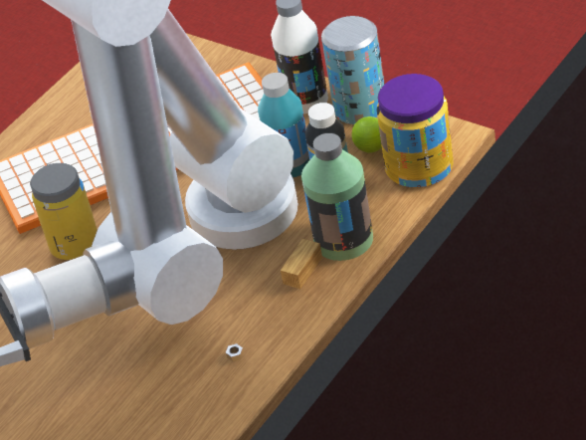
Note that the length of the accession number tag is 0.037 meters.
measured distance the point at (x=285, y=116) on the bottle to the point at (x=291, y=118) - 0.008 meters
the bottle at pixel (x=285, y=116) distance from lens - 1.97 meters
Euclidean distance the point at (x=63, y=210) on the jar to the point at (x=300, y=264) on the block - 0.275 meters
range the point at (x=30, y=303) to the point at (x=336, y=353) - 0.64 meters
